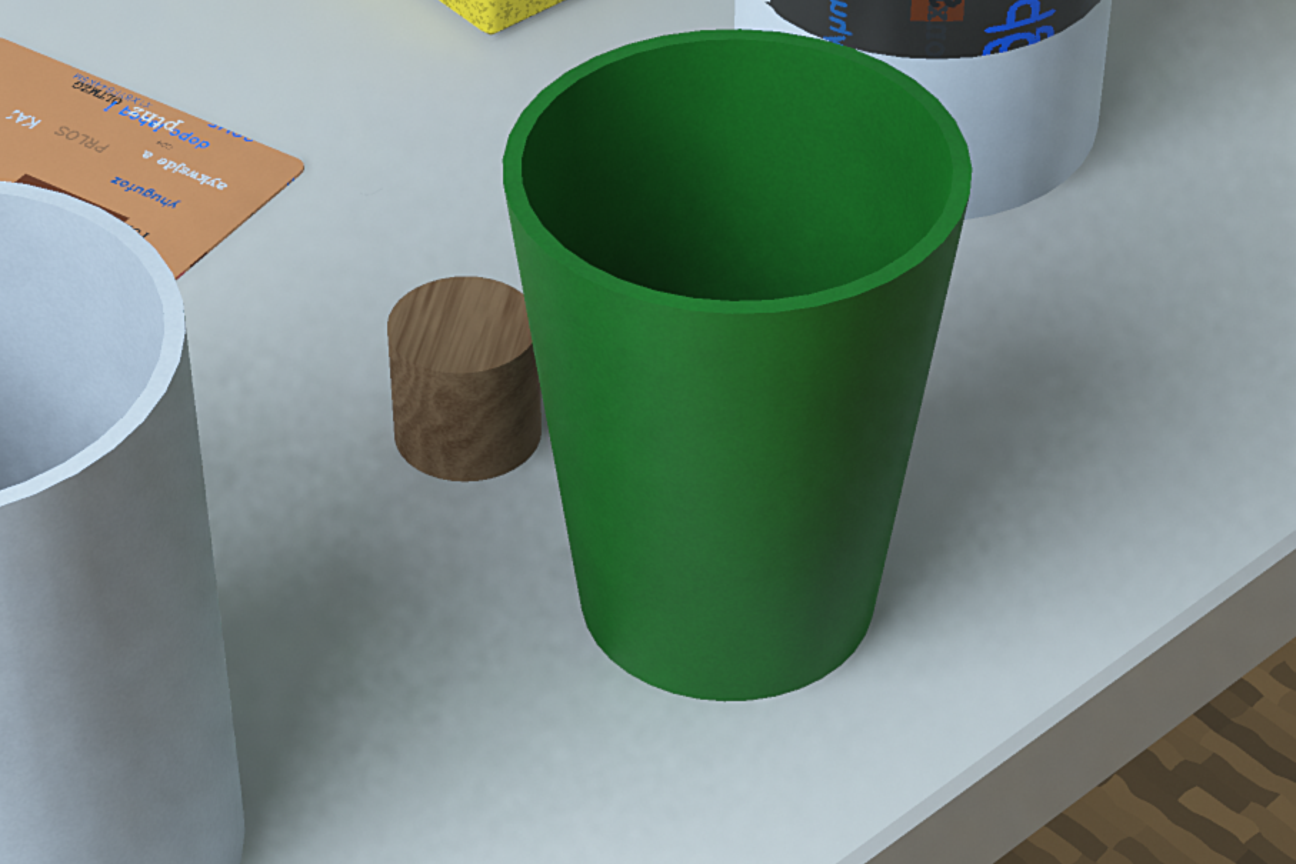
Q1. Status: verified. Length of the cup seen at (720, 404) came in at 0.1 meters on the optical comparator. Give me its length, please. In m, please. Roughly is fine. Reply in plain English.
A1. The true length of the cup seen at (720, 404), not its pixel size, is 0.1 meters.

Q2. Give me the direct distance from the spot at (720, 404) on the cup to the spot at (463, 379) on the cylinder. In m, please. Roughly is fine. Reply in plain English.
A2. The direct distance between the spot at (720, 404) on the cup and the spot at (463, 379) on the cylinder works out to 0.08 meters.

